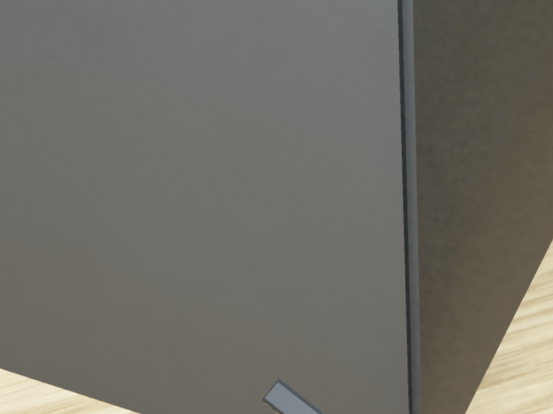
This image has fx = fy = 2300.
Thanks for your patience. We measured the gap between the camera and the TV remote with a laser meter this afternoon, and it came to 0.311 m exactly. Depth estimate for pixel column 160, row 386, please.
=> roughly 0.886 m
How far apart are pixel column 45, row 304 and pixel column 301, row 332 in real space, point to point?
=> roughly 0.113 m
